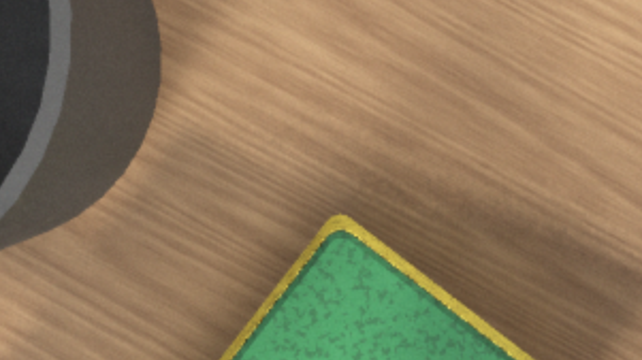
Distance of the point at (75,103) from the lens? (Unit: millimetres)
156 mm
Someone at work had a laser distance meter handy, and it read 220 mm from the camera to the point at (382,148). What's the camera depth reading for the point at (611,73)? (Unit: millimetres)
218 mm
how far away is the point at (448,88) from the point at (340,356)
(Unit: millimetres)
67 mm
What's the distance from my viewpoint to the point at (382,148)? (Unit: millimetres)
220 mm
